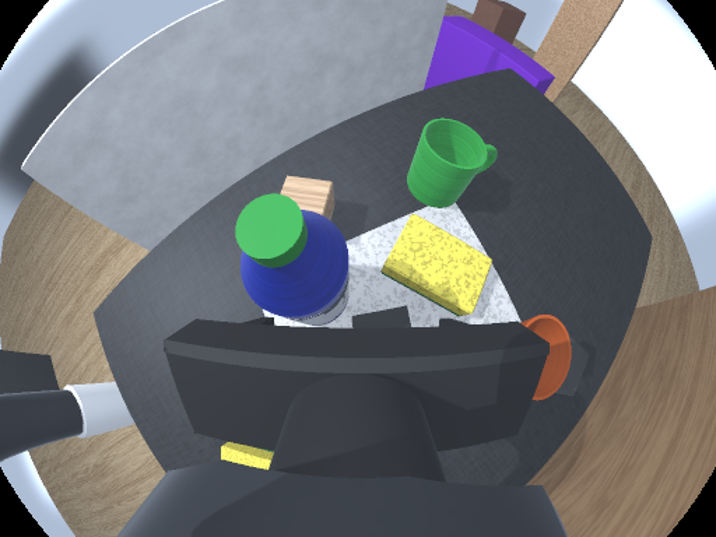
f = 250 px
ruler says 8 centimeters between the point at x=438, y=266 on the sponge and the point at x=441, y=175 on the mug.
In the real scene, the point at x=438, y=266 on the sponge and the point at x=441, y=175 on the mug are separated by 8 centimeters, point to point.
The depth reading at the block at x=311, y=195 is 20.8 centimeters.
